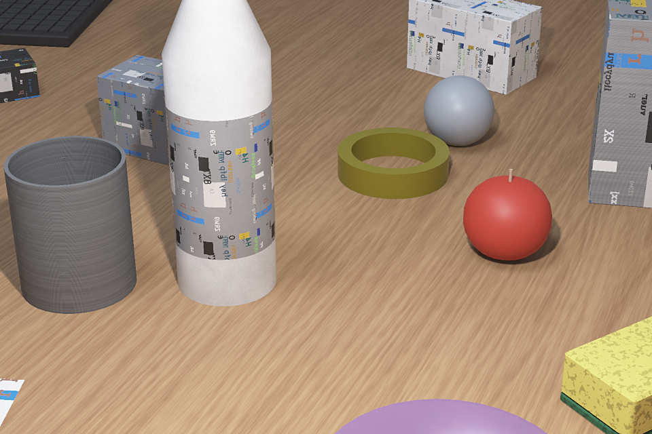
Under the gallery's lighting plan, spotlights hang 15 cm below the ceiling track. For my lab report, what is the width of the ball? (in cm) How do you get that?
Distance from the camera ≈ 110.8 cm
Edges: (424, 110), (494, 110)
Apparent size = 494 − 424 = 70 px
Focal length ≈ 1190 px
True size = distance from the camera × apparent size ÷ focal length = 110.8 × 70 ÷ 1190 = 6.5 cm
